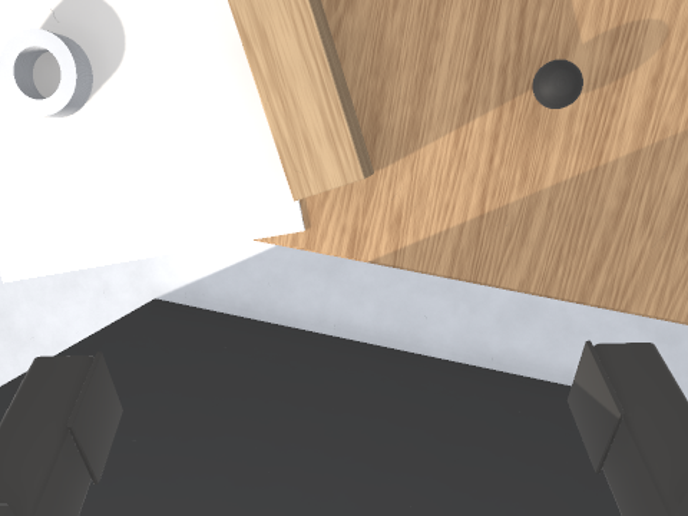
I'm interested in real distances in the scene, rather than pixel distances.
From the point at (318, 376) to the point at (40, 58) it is 59.6 centimeters.
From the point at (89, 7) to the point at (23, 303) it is 90.3 centimeters.
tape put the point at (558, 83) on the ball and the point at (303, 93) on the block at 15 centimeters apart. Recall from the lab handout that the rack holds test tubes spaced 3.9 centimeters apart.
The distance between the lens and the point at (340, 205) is 42 centimeters.
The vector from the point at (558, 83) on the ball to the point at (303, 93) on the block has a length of 15 centimeters.
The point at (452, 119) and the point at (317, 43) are 10.9 centimeters apart.
